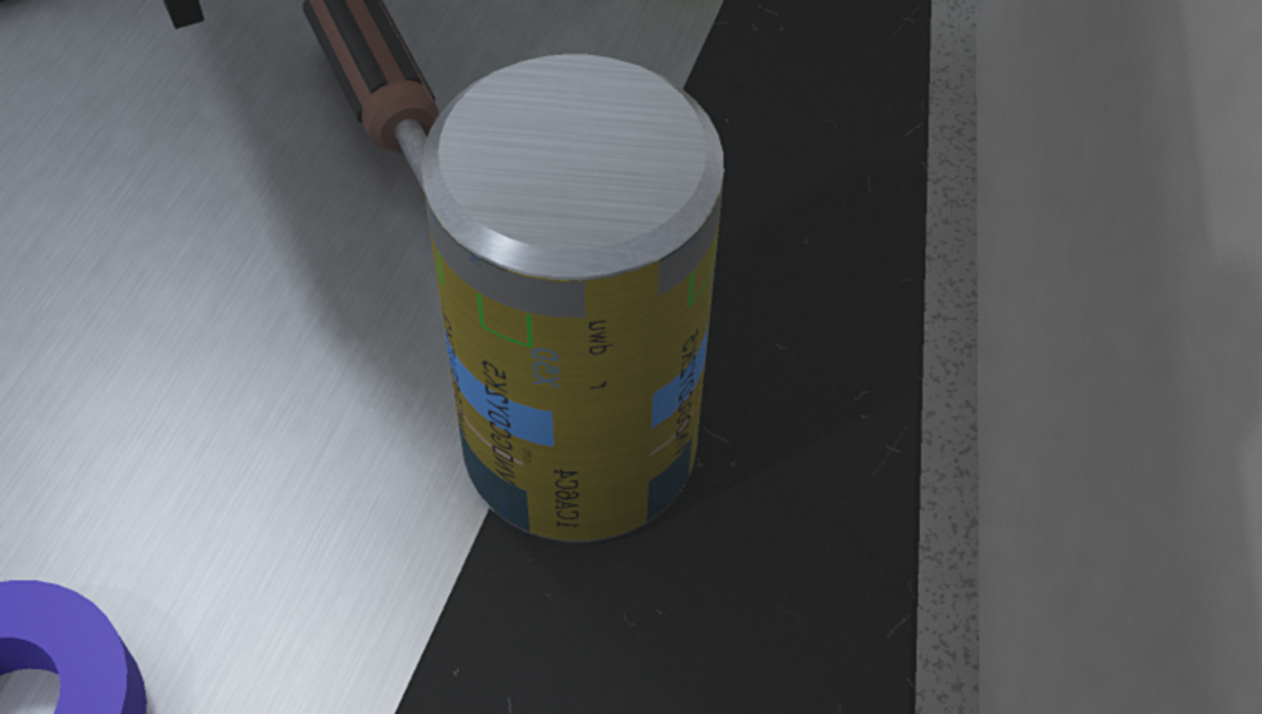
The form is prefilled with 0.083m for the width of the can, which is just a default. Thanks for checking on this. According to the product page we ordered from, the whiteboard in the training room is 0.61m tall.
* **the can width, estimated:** 0.063m.
